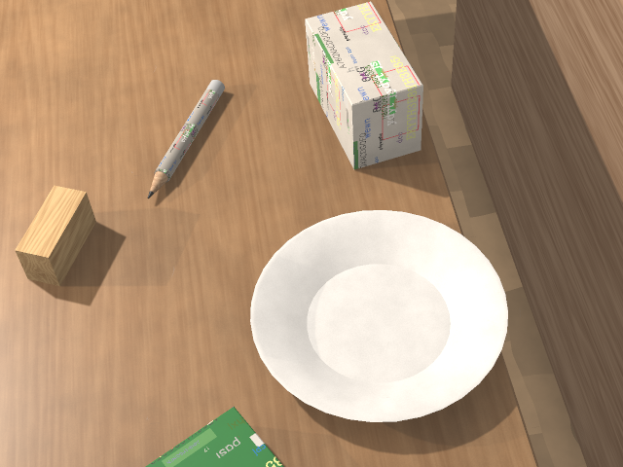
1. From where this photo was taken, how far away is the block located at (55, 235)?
80.1 centimeters.
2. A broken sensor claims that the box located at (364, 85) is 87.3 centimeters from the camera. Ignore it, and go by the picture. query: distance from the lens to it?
83.1 centimeters.
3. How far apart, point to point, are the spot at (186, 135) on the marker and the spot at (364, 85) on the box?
16.8 centimeters.
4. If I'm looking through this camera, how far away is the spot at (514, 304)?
174.6 centimeters.
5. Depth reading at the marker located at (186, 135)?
89.5 centimeters.
